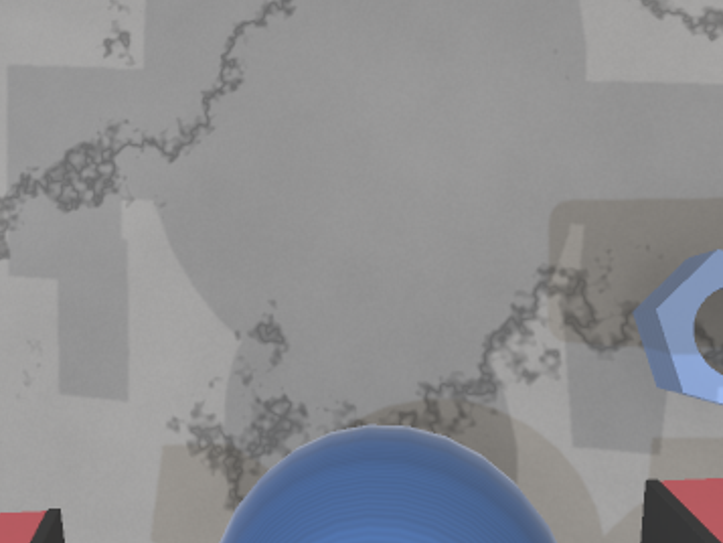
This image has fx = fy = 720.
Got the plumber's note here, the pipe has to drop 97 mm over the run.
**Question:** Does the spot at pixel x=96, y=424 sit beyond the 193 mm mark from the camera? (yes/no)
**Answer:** no

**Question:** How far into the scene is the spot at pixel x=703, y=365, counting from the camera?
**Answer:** around 131 mm

